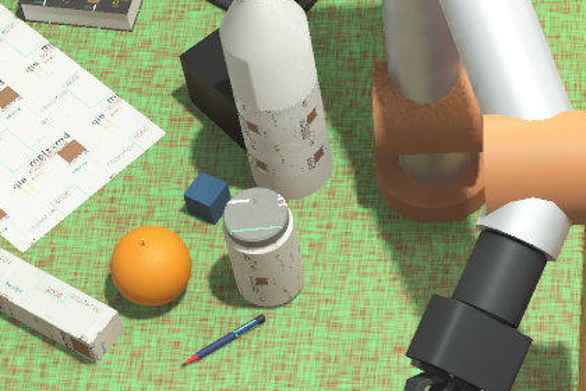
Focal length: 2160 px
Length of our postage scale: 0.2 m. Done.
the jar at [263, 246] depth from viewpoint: 2.1 m
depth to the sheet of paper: 2.4 m
